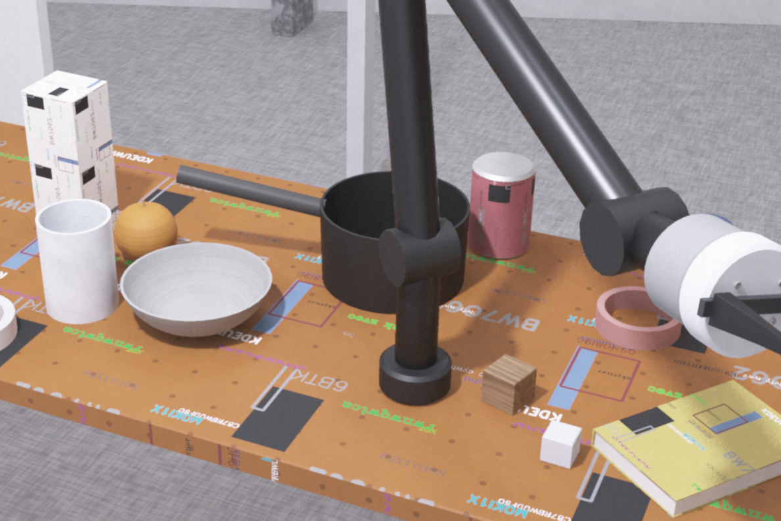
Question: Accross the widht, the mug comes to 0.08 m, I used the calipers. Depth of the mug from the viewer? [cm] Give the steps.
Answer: Real span ~ 8.0 cm (from the question)
Endpoints: (41, 266), (114, 257)
Span in the image = sqrt((114 - 41)**2 + (266 - 257)**2) = 74 px
Focal length ~ 1350 px
Distance from the camera = focal length * real span / span in the image = 1350 * 8.0 / 74 = 145.9 cm
